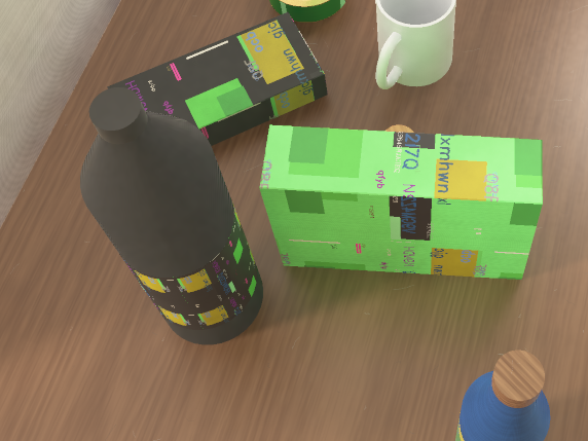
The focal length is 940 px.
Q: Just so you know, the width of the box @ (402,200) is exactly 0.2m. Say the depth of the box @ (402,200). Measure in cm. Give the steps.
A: Actual size ≈ 20.0 cm (from the question)
Opposite edges: (261, 194), (540, 210)
Size in pixels = sqrt((540 - 261)^2 + (210 - 194)^2) = 279 px
Distance = focal length * actual size / size in pixels = 940 * 20.0 / 279 = 67.4 cm
